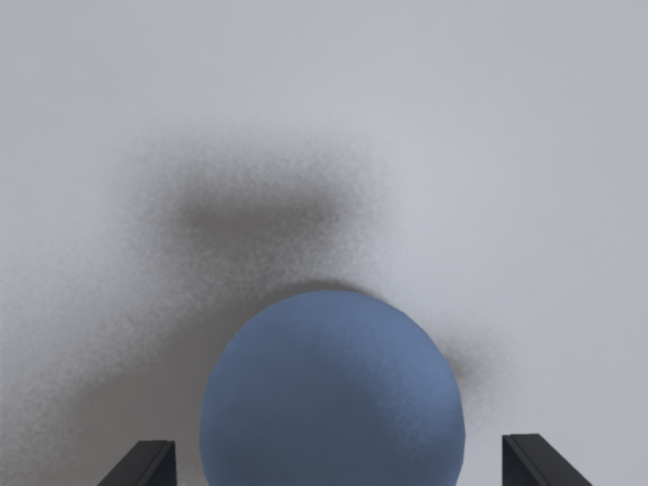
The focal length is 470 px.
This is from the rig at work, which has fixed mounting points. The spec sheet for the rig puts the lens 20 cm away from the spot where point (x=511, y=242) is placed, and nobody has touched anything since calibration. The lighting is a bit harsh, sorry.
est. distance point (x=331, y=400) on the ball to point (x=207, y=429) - 4.2 cm
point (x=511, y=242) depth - 20 cm
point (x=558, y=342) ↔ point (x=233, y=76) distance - 17.8 cm
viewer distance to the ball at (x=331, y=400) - 12.2 cm
